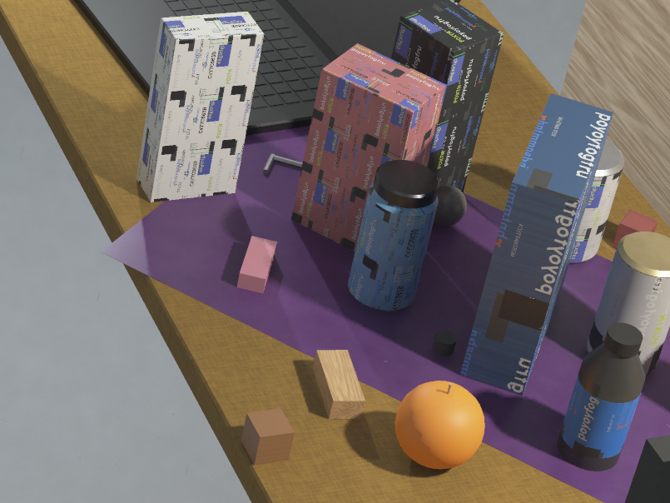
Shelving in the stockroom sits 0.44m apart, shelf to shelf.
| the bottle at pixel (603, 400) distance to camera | 1.92m |
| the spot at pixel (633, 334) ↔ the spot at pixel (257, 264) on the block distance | 0.37m |
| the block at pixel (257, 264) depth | 2.09m |
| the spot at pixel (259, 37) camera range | 2.1m |
